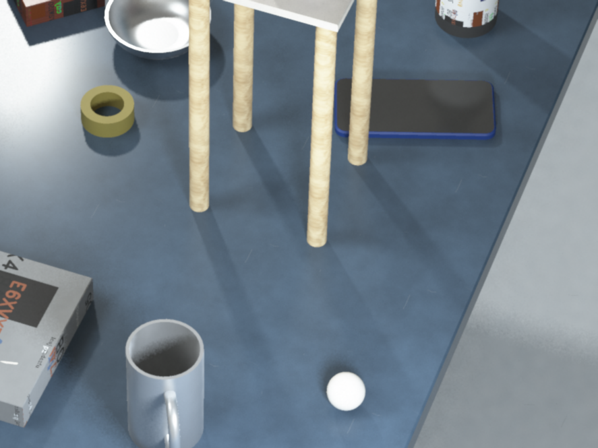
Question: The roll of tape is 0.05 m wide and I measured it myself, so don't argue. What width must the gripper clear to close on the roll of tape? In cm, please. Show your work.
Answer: True size = 5.0 cm (given)
No estimate is needed, so the answer is 5.0 cm.
